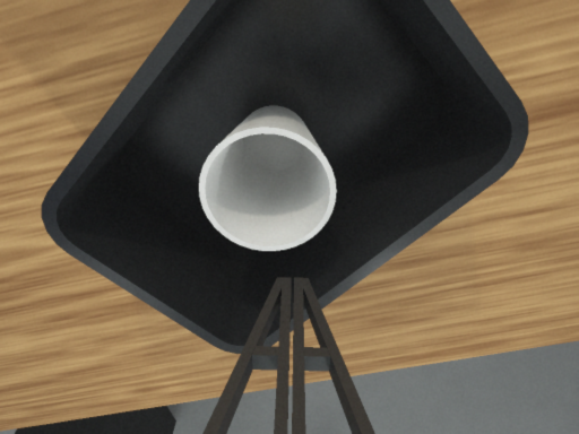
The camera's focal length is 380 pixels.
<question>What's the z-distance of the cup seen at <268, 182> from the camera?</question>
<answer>around 26.1 centimetres</answer>
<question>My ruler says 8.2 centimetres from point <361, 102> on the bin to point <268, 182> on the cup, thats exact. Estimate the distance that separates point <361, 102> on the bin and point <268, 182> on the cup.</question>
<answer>8.2 centimetres</answer>
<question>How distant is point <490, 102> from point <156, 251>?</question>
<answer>around 21.4 centimetres</answer>
